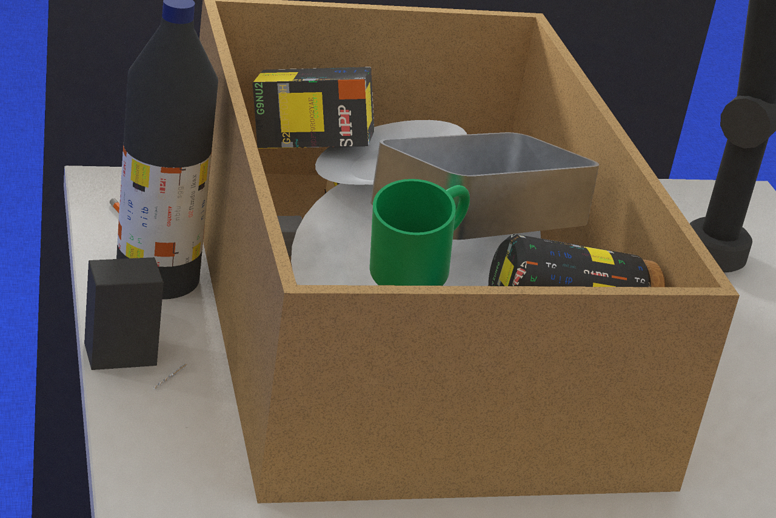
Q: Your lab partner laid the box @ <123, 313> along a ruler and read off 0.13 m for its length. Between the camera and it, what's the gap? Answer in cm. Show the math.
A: Physical span = 13.0 cm (your figure)
Edge pixels: (121, 368), (126, 258)
Span in pixels = √((126 − 121)² + (368 − 258)²) = 110 px
Focal length ≈ 1590 px
Depth = focal length × physical span ÷ span in pixels = 1590 × 13.0 ÷ 110 = 187.9 cm
